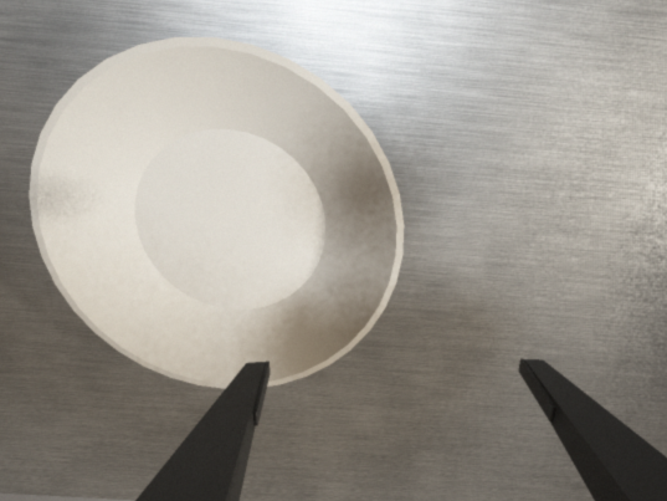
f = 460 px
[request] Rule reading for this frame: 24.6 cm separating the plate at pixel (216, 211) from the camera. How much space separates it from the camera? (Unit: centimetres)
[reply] 24.6
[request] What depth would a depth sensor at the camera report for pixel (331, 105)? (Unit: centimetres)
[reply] 20.5
